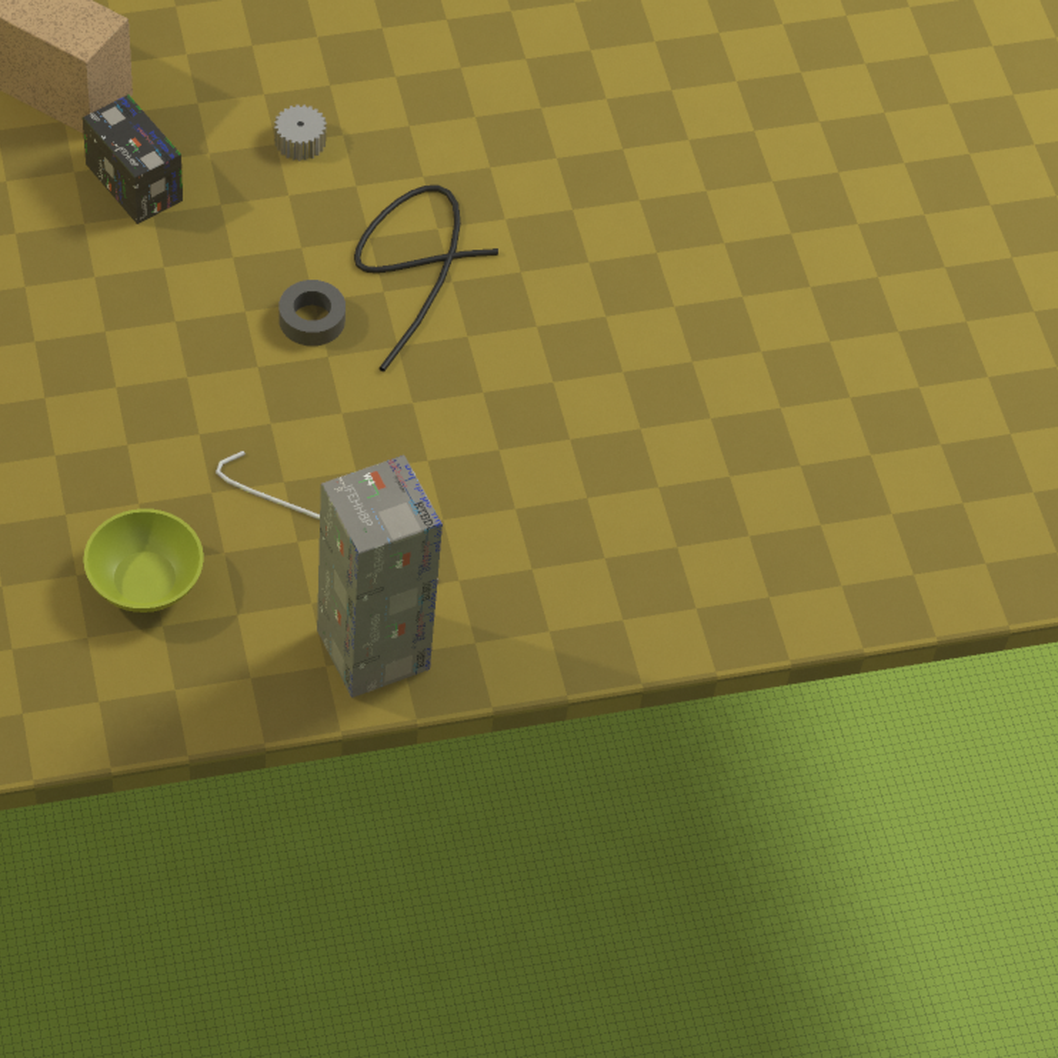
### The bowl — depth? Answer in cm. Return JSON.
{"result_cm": 240}

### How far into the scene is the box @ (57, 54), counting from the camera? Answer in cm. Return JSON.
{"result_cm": 258}

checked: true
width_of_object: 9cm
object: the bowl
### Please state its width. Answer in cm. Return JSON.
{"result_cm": 9}

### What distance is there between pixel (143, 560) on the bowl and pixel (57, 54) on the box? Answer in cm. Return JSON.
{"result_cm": 47}

